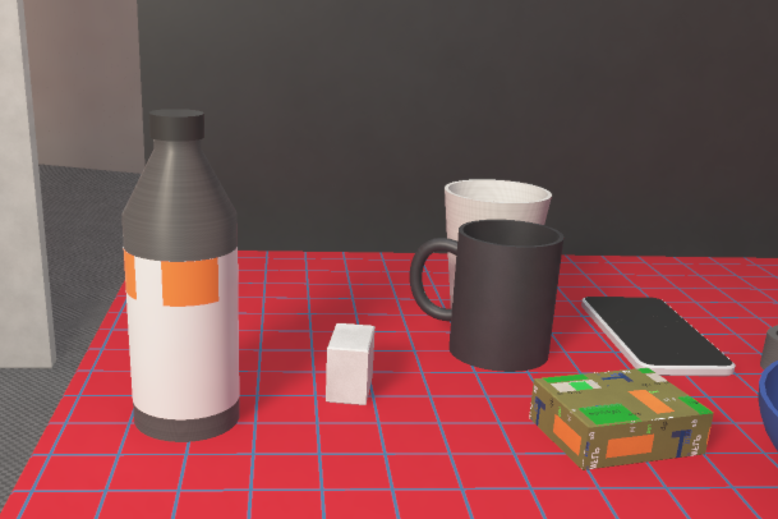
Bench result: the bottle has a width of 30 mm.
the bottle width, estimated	30 mm.
